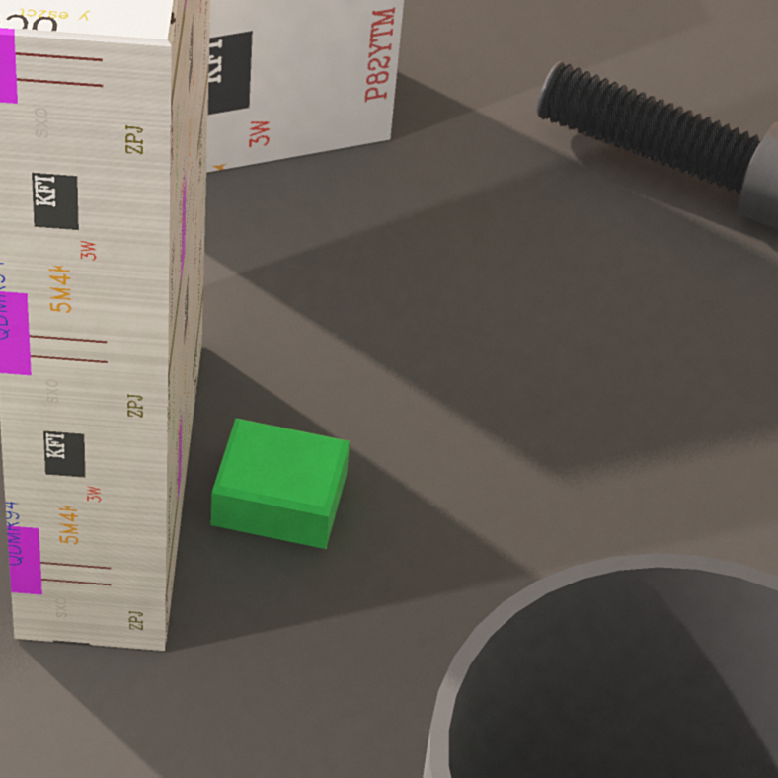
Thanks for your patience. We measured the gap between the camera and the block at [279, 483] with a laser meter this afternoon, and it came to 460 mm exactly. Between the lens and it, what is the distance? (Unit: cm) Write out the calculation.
Distance ≈ 46.0 cm (your figure)
Answer: 46.0 cm
